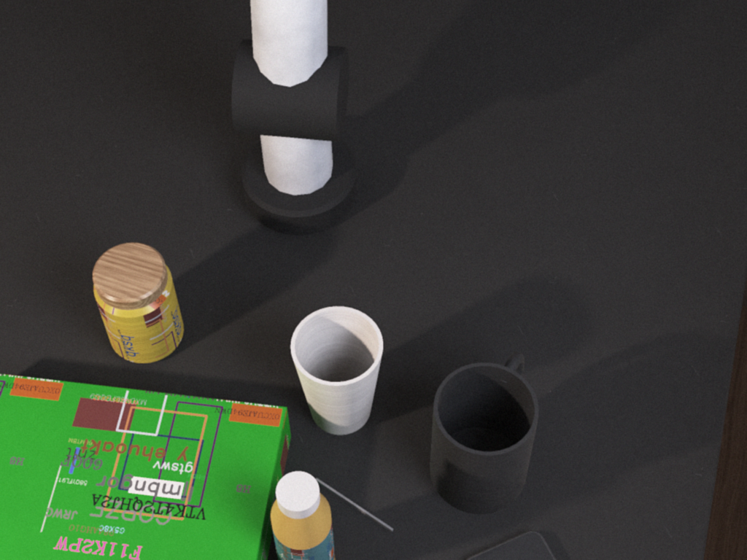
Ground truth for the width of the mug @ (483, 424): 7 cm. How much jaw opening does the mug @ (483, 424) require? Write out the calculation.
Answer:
True span ≈ 7.0 cm (from the question)
There's nothing to calculate: the width is 7.0 cm.
